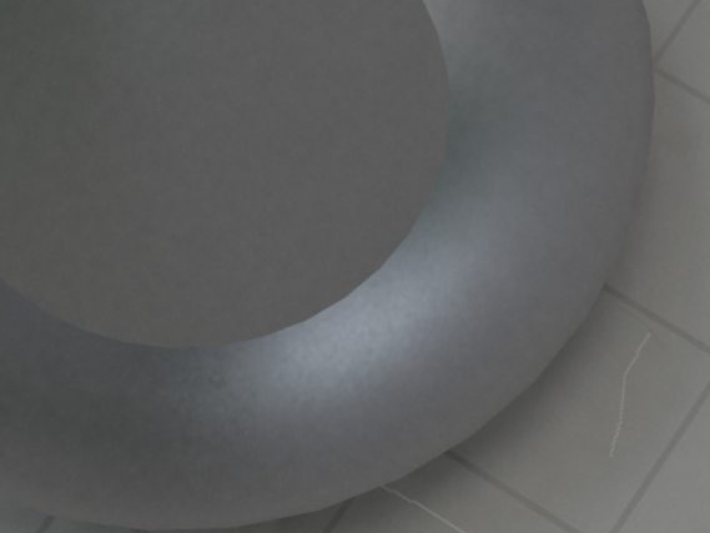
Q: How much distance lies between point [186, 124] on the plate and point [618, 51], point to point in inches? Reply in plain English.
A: Roughly 3 inches in a straight line.
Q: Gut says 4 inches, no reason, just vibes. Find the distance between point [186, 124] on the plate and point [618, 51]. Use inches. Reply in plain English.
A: They're about 3 inches apart.
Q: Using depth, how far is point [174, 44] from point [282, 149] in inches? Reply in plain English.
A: Around 1 inch, point to point.
